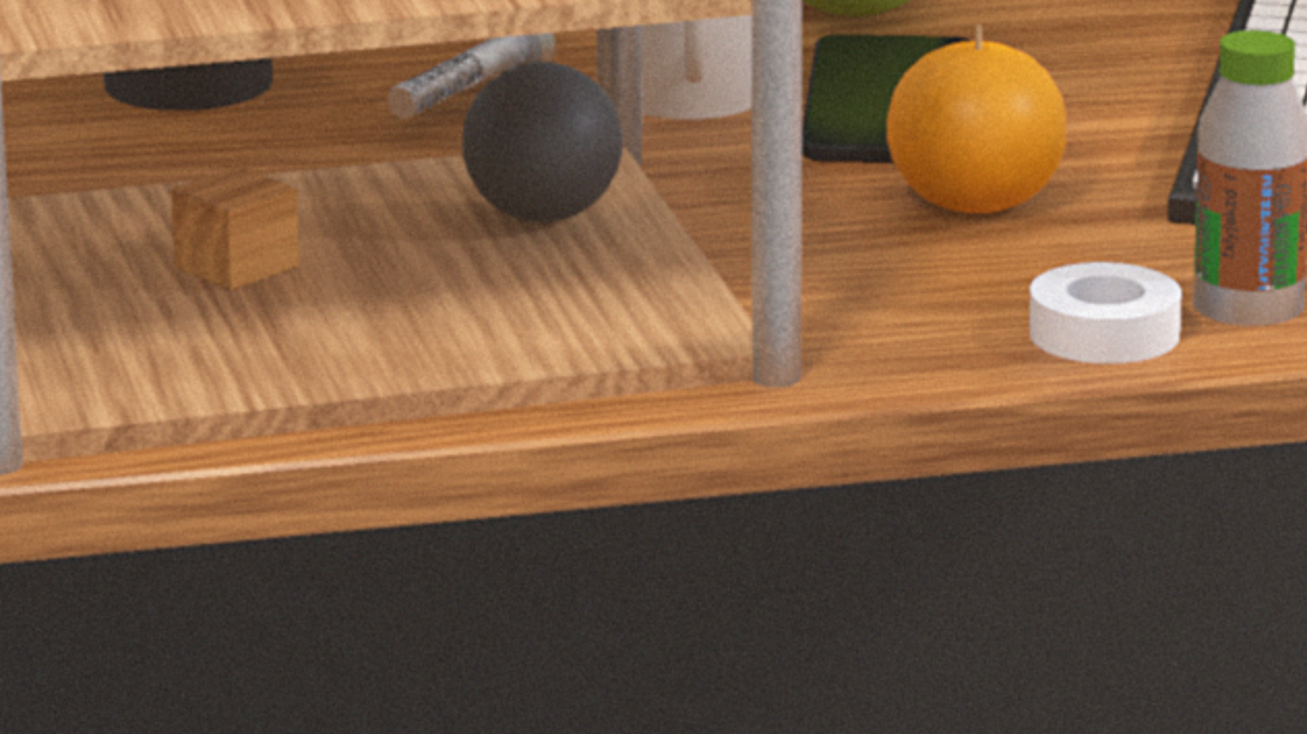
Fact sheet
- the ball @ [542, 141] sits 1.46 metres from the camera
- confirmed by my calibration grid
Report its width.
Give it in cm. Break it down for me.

Distance from the camera ≈ 146.0 cm (given)
Edge pixels: (462, 142), (621, 142)
Size in the image = 621 − 462 = 159 px
Focal length ≈ 4770 px
Physical size = distance from the camera × size in the image ÷ focal length = 146.0 × 159 ÷ 4770 = 4.9 cm
